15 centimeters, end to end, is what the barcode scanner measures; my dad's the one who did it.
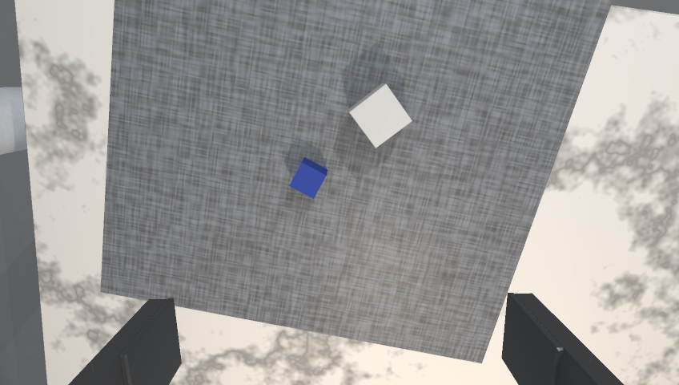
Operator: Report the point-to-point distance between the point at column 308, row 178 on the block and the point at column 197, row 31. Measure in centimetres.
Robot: 17.2 centimeters
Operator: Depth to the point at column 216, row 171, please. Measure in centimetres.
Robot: 40.5 centimeters
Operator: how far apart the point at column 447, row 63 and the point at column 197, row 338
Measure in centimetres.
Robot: 40.6 centimeters
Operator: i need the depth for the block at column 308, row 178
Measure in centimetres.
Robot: 37.9 centimeters
